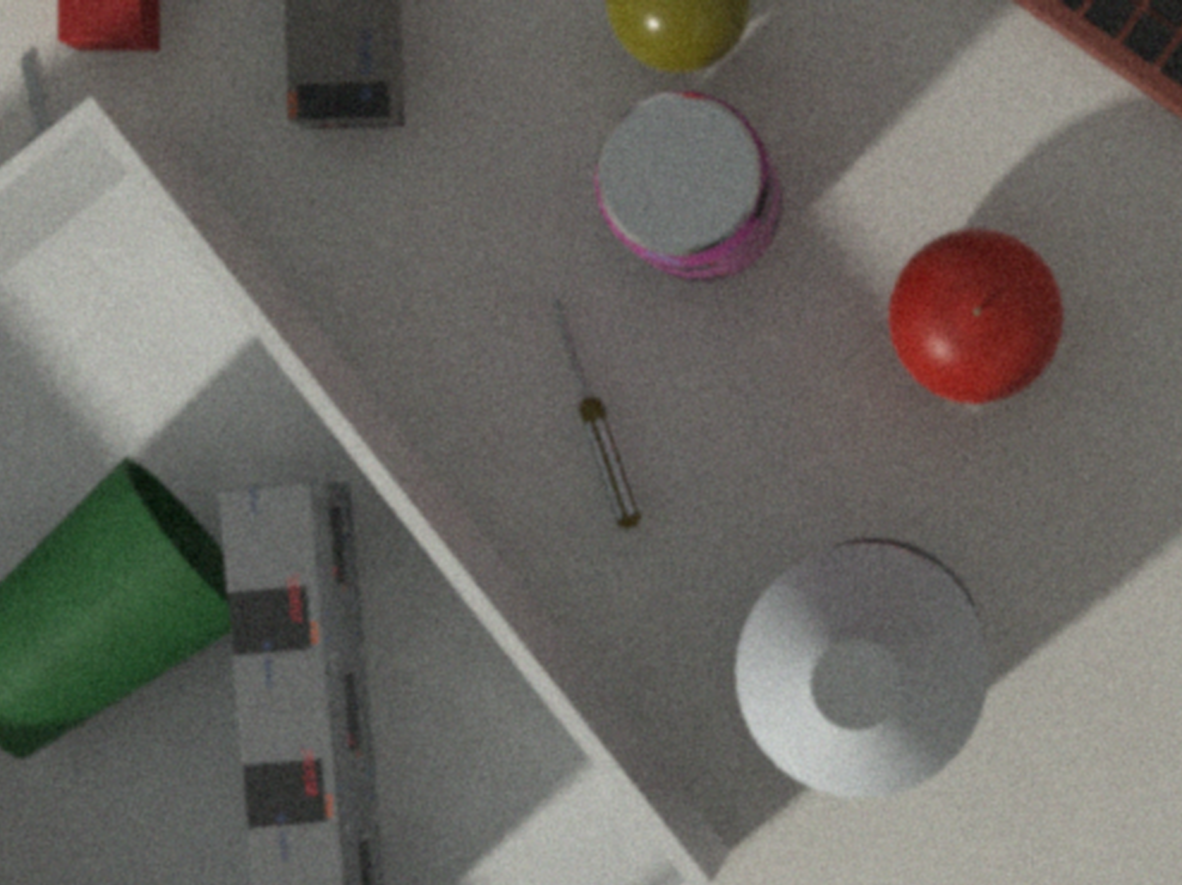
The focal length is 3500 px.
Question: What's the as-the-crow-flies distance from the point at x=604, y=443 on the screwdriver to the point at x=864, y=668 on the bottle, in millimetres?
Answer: 330mm

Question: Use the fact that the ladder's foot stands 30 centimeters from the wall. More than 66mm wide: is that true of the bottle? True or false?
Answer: True

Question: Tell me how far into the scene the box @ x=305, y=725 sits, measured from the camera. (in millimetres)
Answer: 1360mm

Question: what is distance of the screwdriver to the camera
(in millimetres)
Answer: 1439mm

